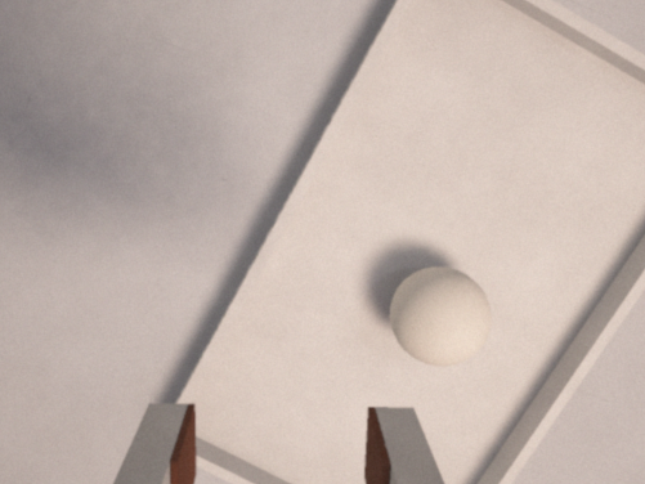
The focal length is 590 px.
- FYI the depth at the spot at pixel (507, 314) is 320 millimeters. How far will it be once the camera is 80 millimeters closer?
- It works out to 240 millimeters.
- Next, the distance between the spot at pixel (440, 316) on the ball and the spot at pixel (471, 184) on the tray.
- In the real scene, the spot at pixel (440, 316) on the ball and the spot at pixel (471, 184) on the tray are separated by 75 millimeters, point to point.
